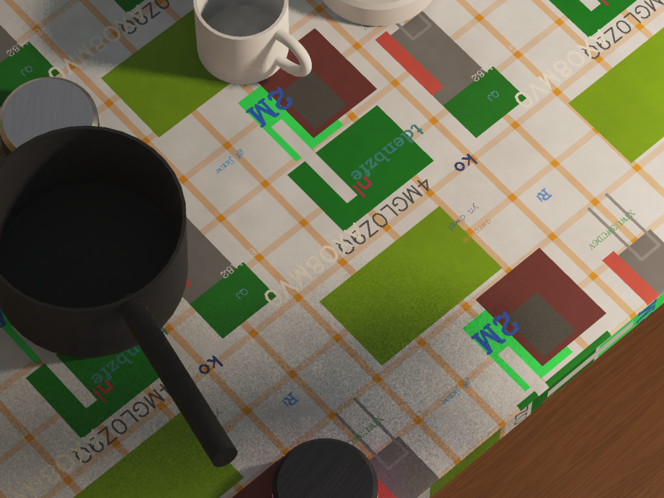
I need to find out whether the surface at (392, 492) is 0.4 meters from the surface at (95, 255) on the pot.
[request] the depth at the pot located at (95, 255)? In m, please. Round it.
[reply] 2.5 meters
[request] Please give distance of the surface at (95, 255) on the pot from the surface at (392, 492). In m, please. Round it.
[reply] 0.3 meters
